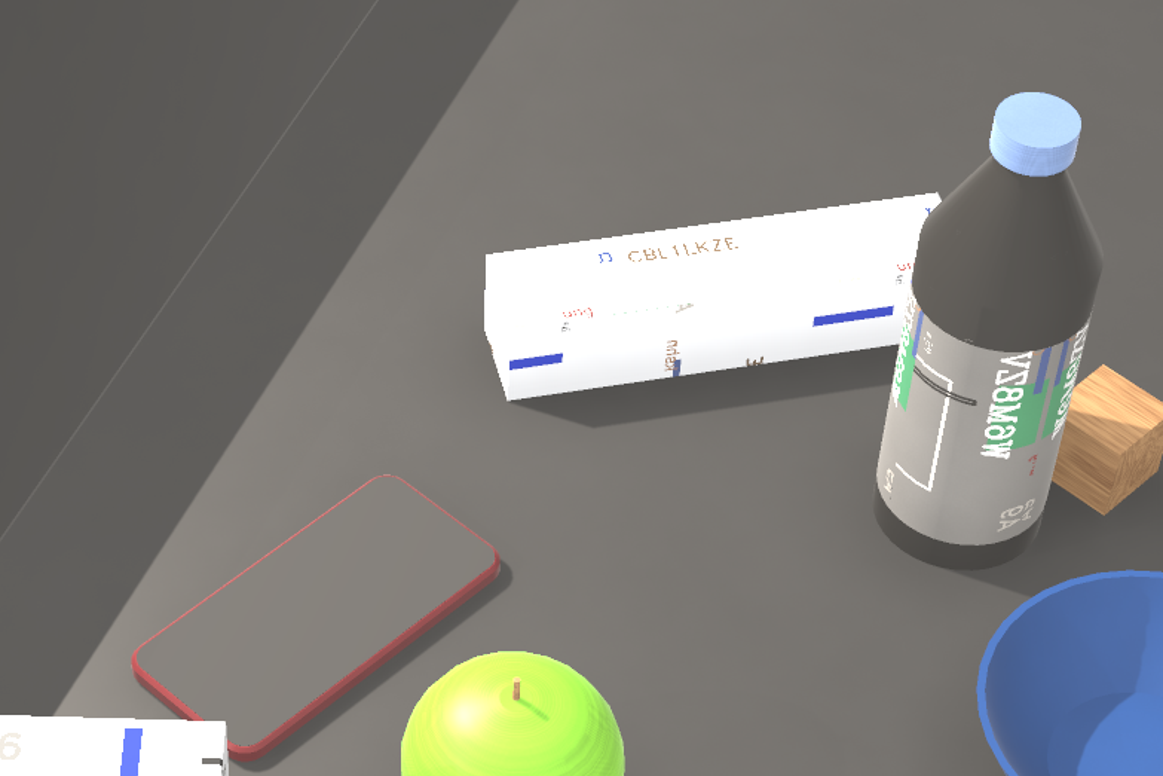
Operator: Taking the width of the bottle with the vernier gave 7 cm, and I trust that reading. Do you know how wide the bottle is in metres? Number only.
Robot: 0.07
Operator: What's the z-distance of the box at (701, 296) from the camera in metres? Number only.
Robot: 1.328
